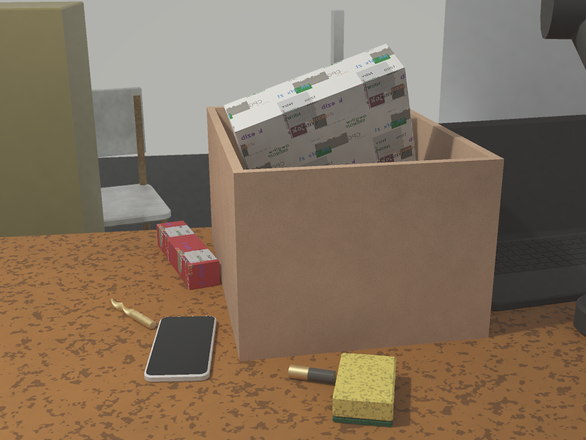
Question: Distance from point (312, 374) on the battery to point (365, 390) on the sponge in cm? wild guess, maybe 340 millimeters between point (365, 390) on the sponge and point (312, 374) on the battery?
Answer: 8.1

